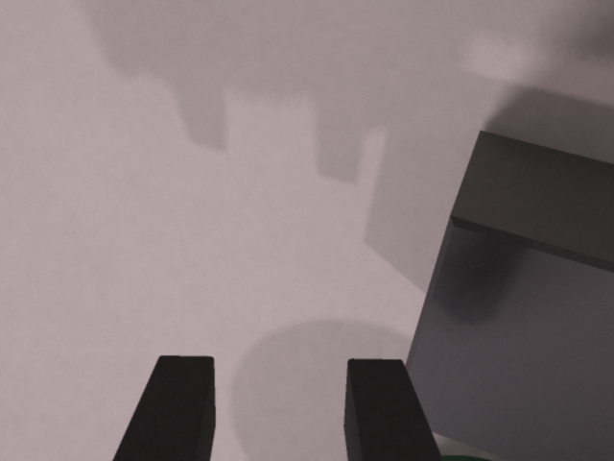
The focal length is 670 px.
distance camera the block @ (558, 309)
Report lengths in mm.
The camera depth at the block @ (558, 309) is 100 mm.

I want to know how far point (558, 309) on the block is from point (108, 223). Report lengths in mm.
In the real scene, point (558, 309) on the block and point (108, 223) are separated by 121 mm, point to point.

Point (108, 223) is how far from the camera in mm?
The distance from the camera to point (108, 223) is 179 mm.

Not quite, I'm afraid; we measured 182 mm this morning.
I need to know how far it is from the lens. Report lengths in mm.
Relative to the camera, point (108, 223) sits at a depth of 182 mm.

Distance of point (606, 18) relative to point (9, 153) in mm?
Going straight from point (9, 153) to point (606, 18) covers 150 mm.

